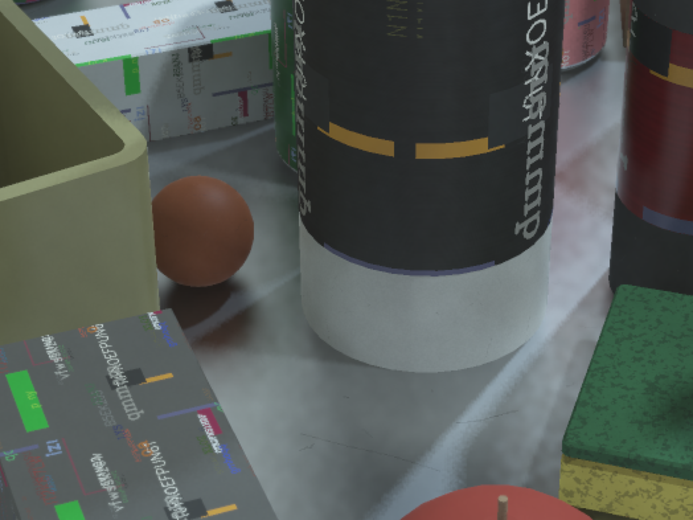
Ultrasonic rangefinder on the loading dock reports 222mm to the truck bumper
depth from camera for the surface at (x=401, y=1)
That's 597mm.
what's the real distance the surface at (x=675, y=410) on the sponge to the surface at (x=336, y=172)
roughly 132mm
